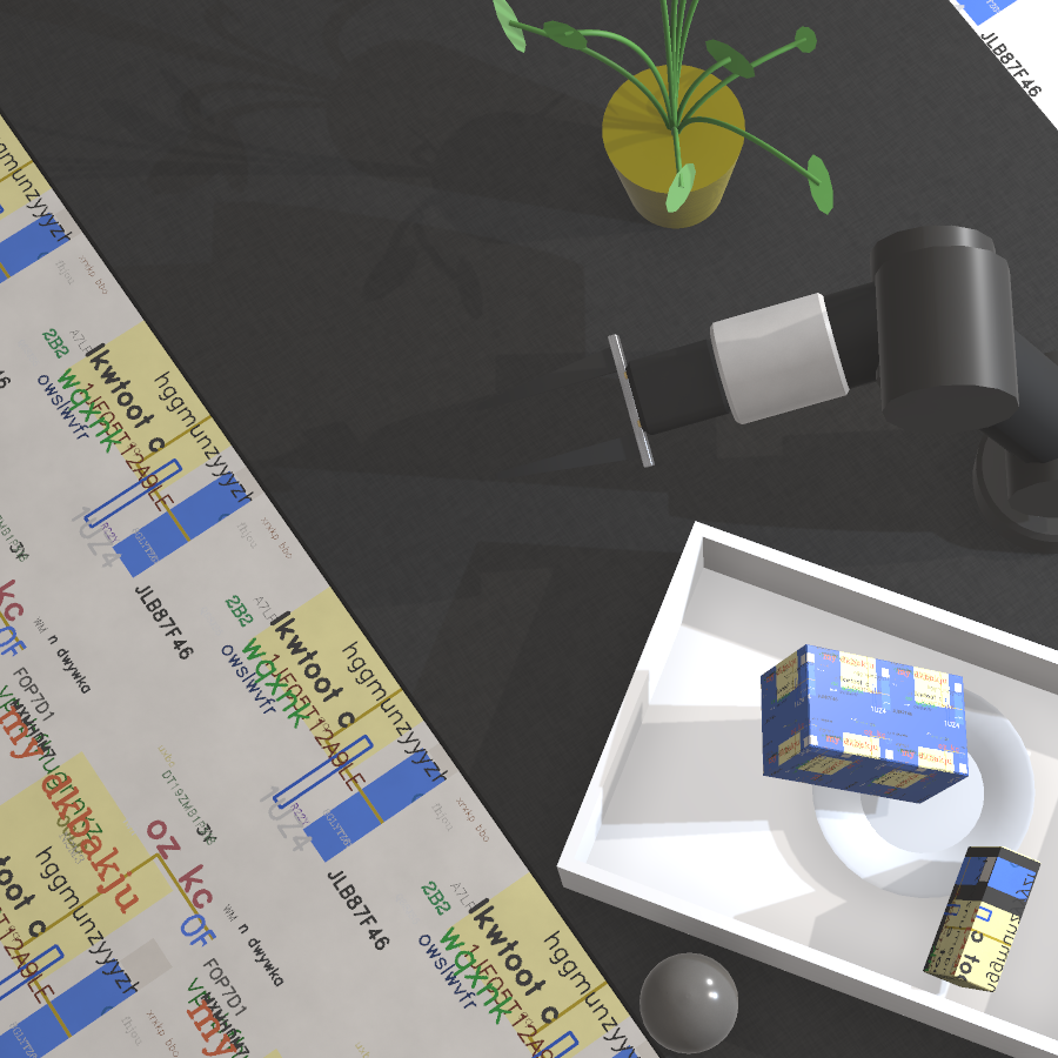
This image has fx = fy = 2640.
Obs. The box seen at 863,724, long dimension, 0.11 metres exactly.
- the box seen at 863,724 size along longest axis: 0.11 metres
